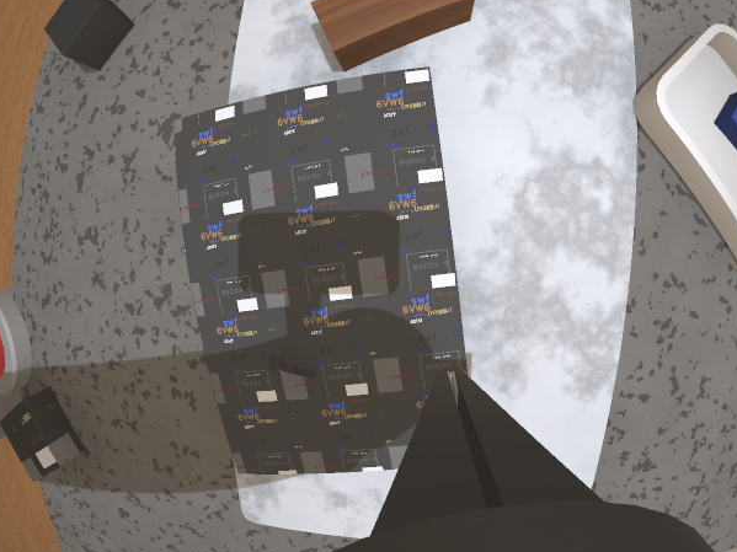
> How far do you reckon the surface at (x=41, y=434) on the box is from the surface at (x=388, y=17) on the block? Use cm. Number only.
37.2
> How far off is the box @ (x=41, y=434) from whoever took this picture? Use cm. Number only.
25.3
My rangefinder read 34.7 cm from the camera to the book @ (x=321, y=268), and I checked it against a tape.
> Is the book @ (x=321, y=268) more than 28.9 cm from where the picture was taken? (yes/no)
Yes.
